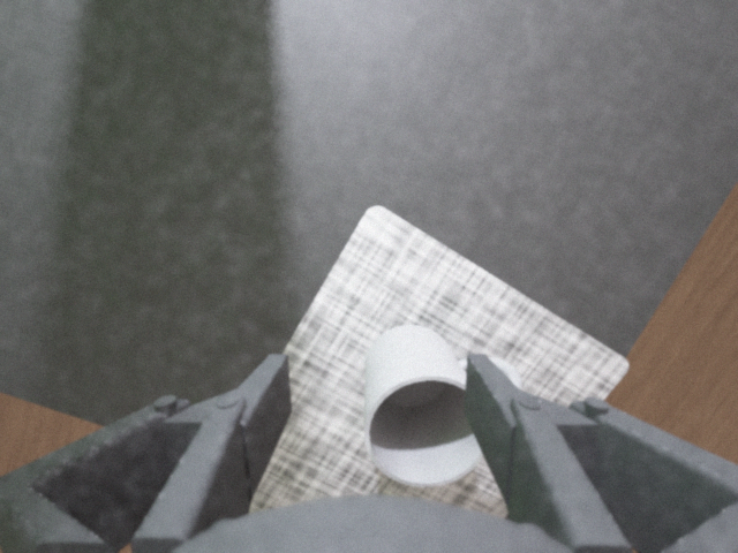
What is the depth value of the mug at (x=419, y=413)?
About 0.277 m
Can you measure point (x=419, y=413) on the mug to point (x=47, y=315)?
About 0.34 m
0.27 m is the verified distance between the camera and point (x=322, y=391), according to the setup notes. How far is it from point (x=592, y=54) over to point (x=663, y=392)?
About 1.51 m
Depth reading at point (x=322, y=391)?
0.27 m
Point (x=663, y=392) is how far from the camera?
About 1.193 m
